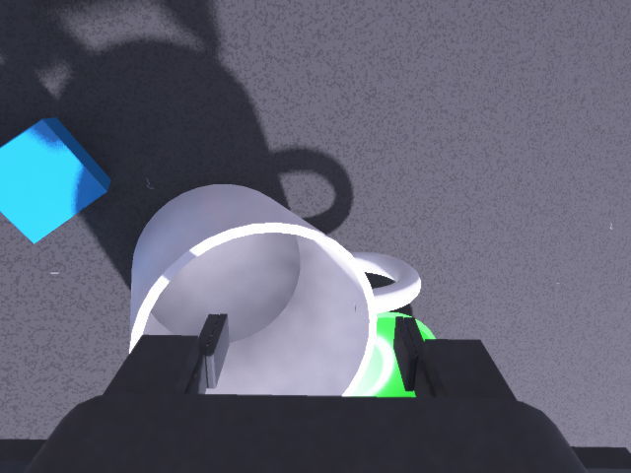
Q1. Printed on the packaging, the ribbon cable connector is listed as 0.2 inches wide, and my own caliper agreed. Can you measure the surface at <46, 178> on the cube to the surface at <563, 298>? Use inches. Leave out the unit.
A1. 12.6

